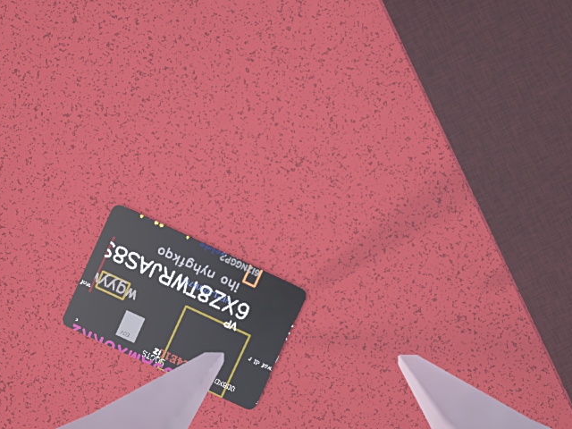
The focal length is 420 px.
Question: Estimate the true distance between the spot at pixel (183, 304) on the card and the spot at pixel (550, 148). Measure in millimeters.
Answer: Roughly 1021 mm.

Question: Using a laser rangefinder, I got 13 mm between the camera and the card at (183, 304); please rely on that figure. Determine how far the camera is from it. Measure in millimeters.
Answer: Roughly 172 mm. The 13 mm figure must have the wrong number or unit.

